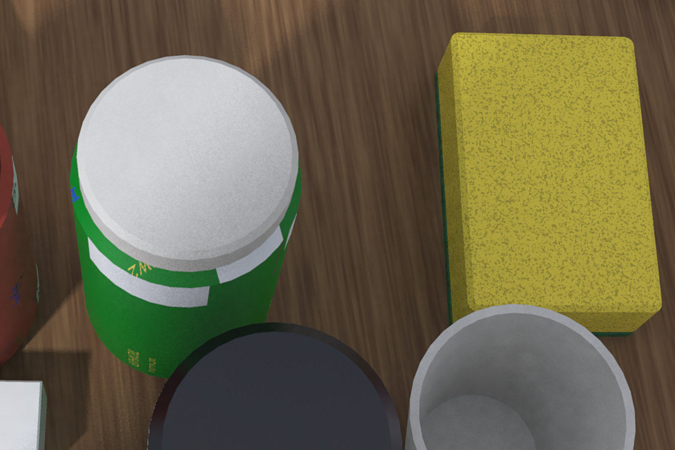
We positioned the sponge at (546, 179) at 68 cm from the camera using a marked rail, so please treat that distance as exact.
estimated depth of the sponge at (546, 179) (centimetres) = 68
